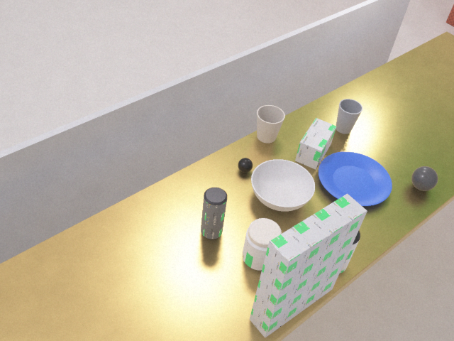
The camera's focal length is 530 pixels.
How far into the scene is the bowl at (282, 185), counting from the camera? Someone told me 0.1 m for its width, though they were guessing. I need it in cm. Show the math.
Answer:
Actual size ≈ 15.9 cm
Opposite edges: (252, 185), (314, 185)
Size in the image = 314 − 252 = 62 px
Depth = focal length × actual size ÷ size in the image = 530 × 15.9 ÷ 62 = 135.9 cm
